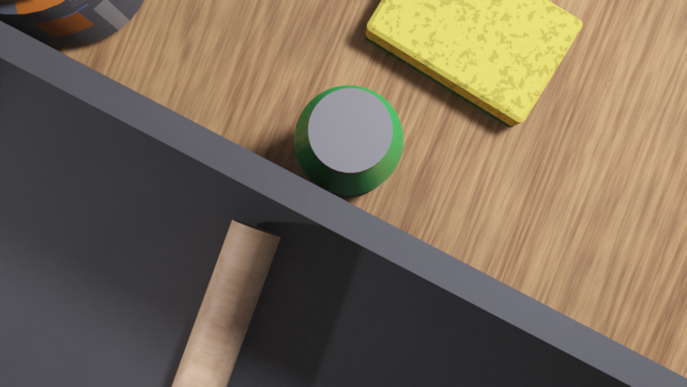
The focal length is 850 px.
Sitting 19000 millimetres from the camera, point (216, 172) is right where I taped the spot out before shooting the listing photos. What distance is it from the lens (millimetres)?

About 427 millimetres, going by the photo. Is 19000 millimetres a typo?

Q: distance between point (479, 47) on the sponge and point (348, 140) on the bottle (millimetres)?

approx. 131 millimetres

